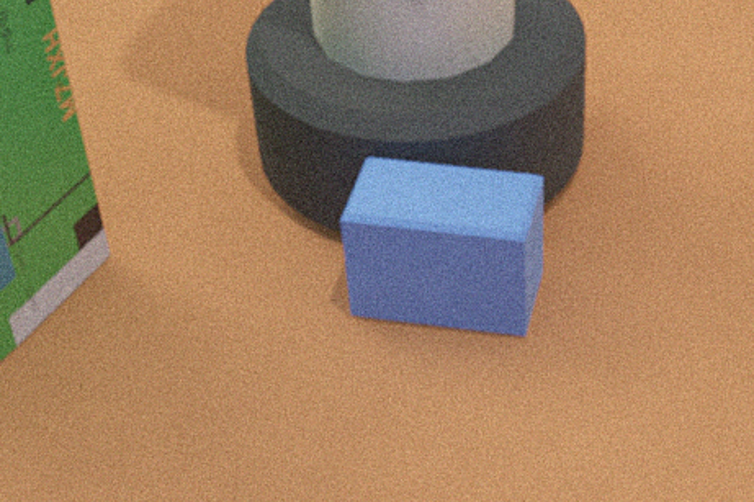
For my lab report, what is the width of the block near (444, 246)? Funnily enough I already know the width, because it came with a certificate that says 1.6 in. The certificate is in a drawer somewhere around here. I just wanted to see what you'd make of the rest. 1.6 in.
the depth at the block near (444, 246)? 12.5 in.
